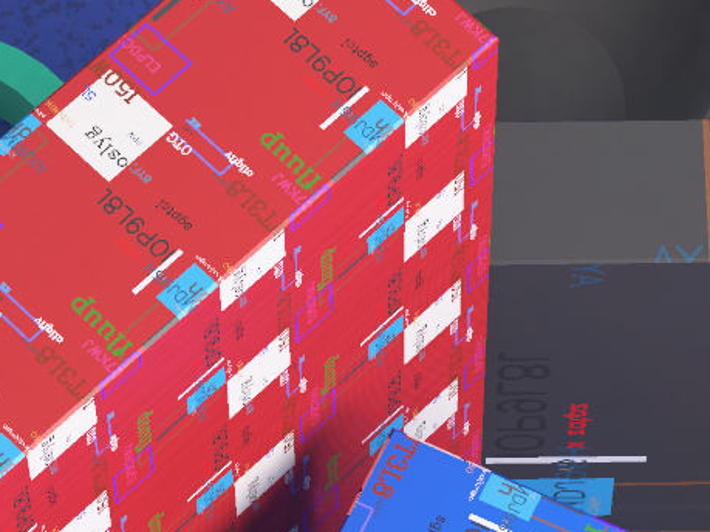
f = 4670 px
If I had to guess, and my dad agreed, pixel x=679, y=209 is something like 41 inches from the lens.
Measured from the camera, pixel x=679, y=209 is 43.7 inches away.
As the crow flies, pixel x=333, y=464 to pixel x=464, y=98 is 5.3 inches.
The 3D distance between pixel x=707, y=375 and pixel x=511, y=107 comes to 6.9 inches.
